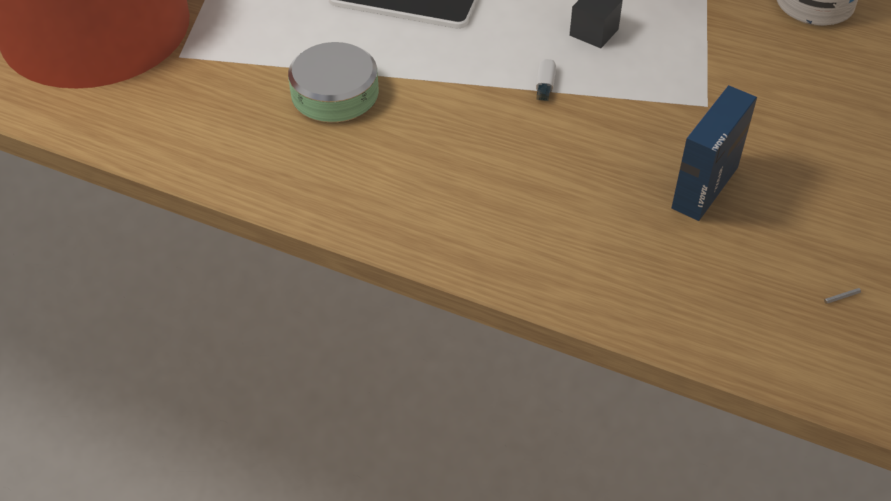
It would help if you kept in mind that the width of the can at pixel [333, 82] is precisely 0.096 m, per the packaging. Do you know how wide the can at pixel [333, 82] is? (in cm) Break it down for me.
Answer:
Real size = 9.6 cm (your figure)
No estimate is needed, so the answer is 9.6 cm.
